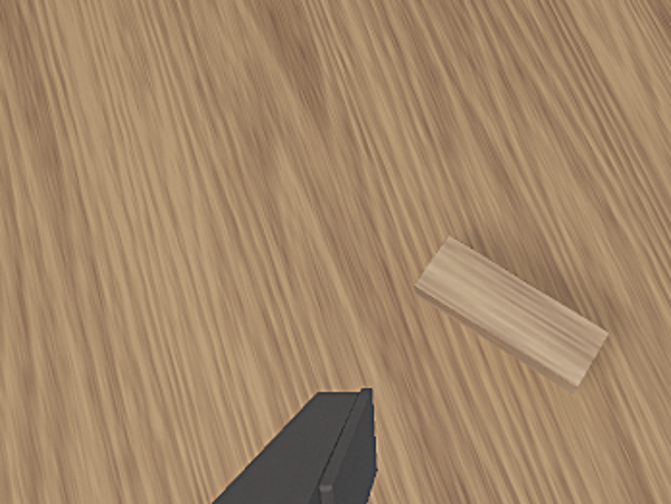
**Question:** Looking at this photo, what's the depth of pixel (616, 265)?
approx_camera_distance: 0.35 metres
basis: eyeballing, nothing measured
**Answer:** About 0.429 metres

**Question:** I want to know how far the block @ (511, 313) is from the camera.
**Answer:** About 0.406 metres

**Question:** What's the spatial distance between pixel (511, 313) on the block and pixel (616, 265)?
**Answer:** About 0.079 metres

